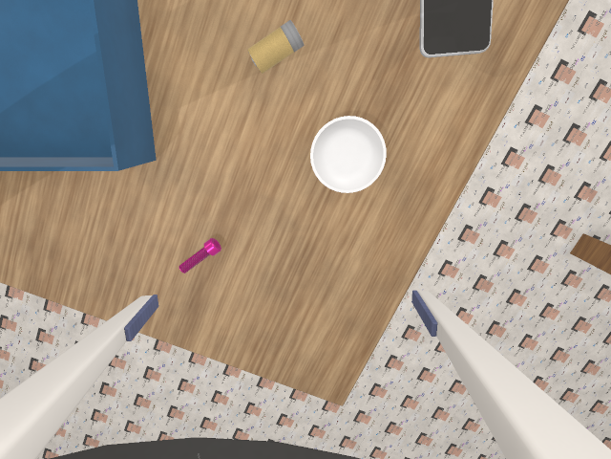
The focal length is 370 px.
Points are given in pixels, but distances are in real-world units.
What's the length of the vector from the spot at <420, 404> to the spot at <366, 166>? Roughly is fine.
Around 1.51 m.

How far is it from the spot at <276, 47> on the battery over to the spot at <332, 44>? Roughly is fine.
Somewhere around 0.06 m.

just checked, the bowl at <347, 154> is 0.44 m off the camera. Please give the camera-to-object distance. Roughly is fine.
The depth is 0.44 m.

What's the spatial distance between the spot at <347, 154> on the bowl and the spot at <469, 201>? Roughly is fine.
I get 1.18 m.

